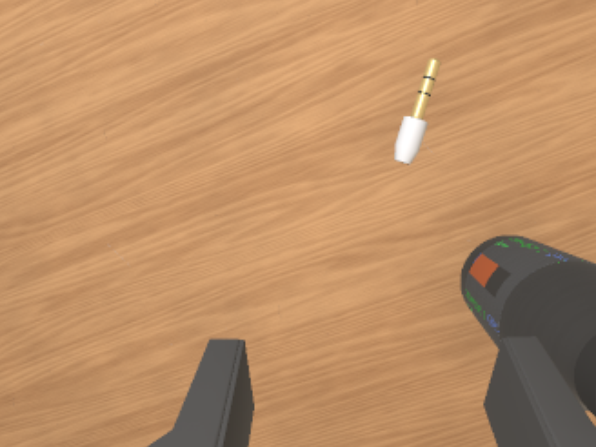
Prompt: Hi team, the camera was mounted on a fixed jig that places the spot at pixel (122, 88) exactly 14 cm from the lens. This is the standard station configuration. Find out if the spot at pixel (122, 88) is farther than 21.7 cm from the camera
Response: no

